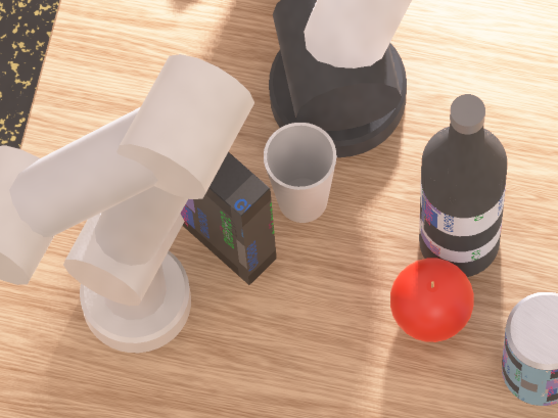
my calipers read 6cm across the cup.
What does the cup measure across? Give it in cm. 6
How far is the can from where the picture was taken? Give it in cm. 262
